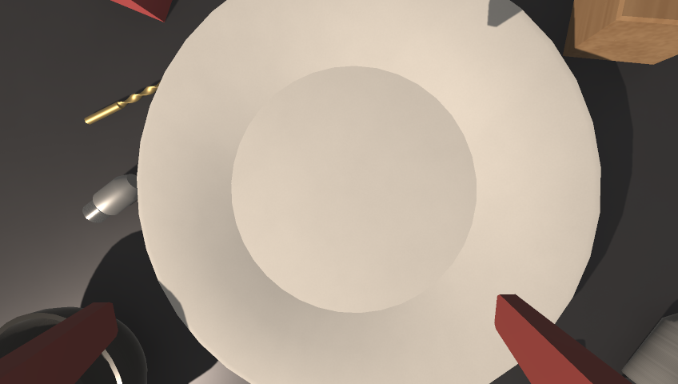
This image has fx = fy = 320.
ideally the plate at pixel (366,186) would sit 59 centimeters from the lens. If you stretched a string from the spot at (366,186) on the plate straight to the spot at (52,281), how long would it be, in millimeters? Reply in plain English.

It comes to 228 millimeters.

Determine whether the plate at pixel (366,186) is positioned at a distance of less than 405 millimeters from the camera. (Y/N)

Y

